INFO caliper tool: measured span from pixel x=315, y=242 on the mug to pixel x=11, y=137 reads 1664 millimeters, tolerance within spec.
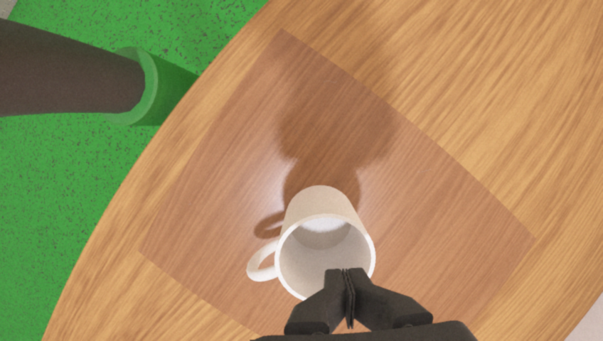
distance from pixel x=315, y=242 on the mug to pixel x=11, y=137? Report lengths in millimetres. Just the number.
1664
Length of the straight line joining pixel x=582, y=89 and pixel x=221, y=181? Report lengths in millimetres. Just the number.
493
